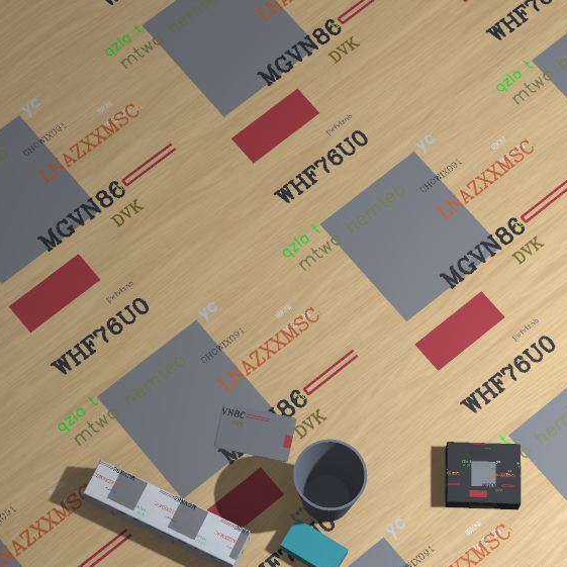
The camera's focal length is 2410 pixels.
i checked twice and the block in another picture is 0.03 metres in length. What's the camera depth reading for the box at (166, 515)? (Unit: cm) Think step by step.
Real size ~ 19.0 cm
Edges: (90, 479), (242, 552)
Size in pixels = sqrt((242 - 90)**2 + (552 - 479)**2) = 169 px
Distance = focal length * real size / size in pixels = 2410 * 19.0 / 169 = 270.9 cm
